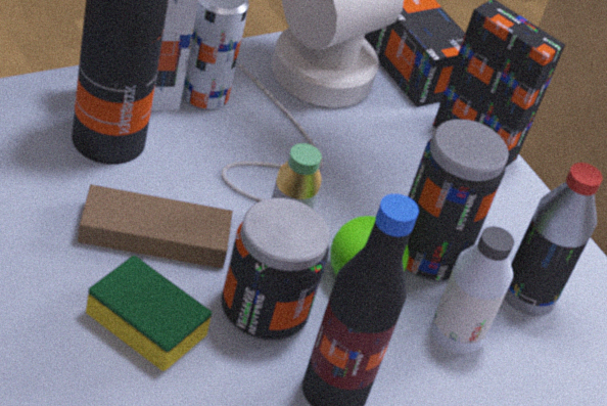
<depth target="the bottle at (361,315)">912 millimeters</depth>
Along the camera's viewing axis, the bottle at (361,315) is 912 millimeters out.
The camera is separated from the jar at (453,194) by 1044 millimeters.
